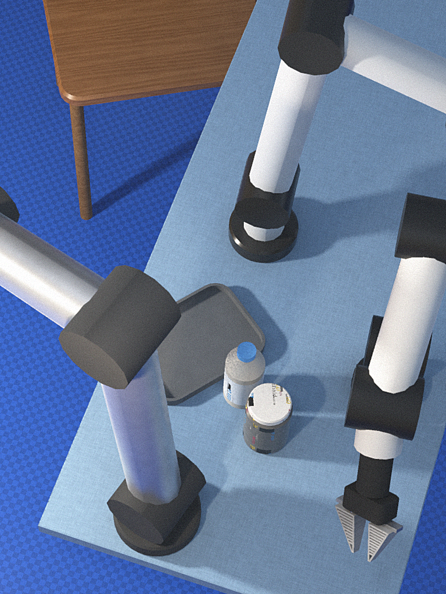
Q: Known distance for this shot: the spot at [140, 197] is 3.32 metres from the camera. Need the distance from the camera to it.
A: 3.32 metres
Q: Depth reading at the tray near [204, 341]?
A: 2.44 metres
